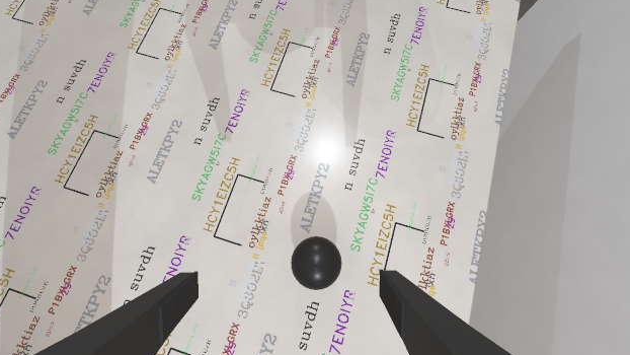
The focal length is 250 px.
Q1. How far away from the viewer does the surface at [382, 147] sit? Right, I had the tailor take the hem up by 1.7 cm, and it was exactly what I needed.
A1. The surface at [382, 147] sits about 23.4 cm away.

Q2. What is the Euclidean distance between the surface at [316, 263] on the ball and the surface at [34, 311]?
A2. 24.4 cm or so.

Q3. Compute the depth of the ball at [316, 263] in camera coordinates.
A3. That's 17.4 cm.

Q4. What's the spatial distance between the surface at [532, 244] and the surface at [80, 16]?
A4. About 81.5 cm.

